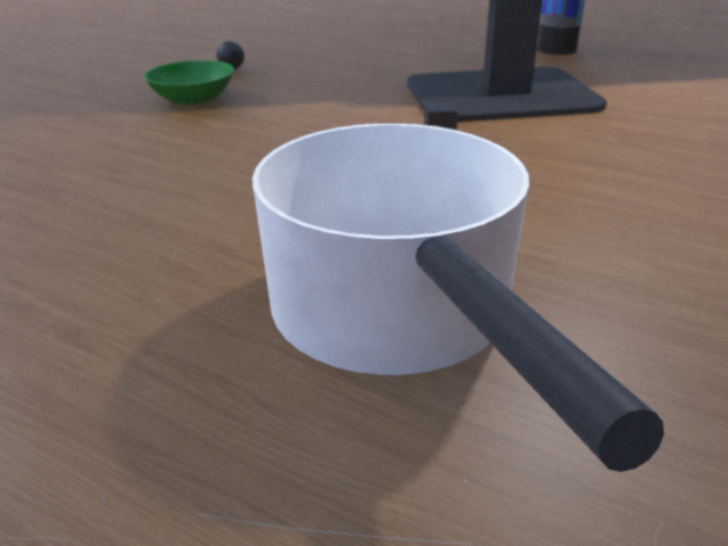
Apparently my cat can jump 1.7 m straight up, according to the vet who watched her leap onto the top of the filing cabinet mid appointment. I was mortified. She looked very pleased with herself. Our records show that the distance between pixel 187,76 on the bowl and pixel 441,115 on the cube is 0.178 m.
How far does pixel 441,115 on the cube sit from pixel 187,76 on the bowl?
0.178 m
